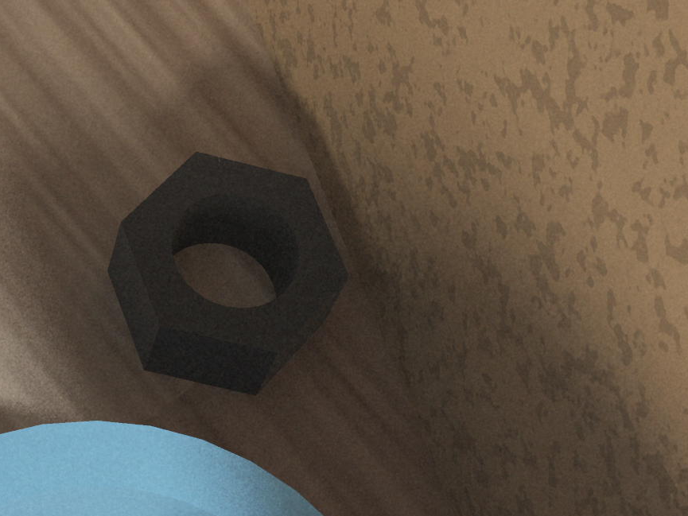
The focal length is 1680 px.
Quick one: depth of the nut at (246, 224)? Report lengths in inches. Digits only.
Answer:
13
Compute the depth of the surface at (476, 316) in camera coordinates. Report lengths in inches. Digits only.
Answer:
12
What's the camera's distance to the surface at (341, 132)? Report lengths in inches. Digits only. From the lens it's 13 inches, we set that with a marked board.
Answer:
13
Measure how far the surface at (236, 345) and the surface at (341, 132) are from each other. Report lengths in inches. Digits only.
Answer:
2
